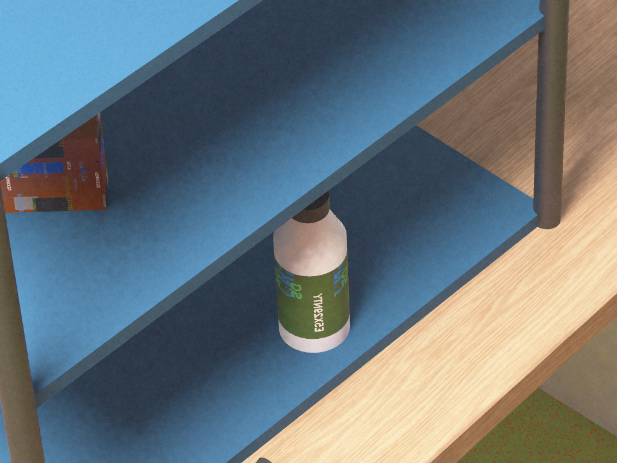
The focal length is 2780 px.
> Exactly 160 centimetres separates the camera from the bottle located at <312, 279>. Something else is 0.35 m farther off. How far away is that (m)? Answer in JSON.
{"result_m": 1.95}
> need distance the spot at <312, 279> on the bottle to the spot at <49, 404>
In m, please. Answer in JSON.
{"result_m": 0.17}
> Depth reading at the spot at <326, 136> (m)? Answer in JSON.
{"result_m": 1.54}
